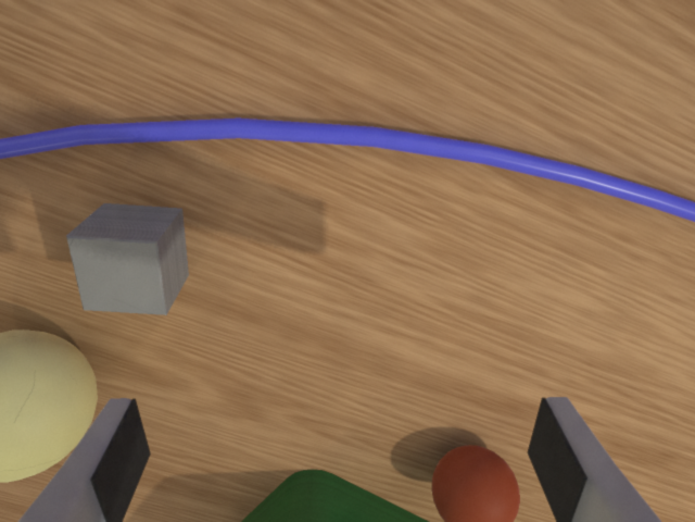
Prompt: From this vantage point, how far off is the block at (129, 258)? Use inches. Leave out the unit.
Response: 6.1

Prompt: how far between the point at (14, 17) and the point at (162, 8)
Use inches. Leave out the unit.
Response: 1.8

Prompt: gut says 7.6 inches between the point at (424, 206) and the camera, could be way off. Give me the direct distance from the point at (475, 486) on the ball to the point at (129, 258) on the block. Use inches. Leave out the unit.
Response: 6.7

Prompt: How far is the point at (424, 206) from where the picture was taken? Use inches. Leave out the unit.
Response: 7

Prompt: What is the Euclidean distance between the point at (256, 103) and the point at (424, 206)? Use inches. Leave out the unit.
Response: 2.7

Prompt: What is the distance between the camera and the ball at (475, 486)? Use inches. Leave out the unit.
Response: 8.2

